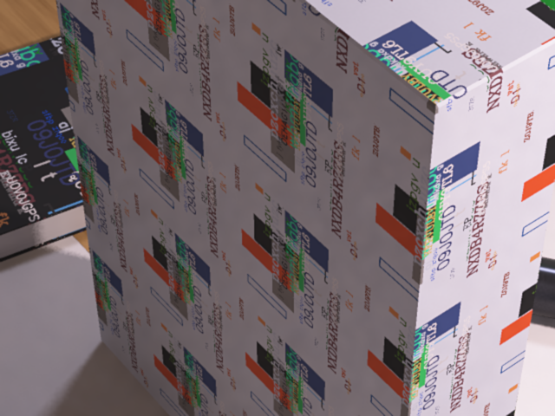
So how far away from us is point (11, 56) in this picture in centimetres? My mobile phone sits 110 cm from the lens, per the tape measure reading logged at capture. 83.3
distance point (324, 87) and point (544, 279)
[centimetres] 29.4
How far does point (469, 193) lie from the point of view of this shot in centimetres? 44.5
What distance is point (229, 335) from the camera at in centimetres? 59.4
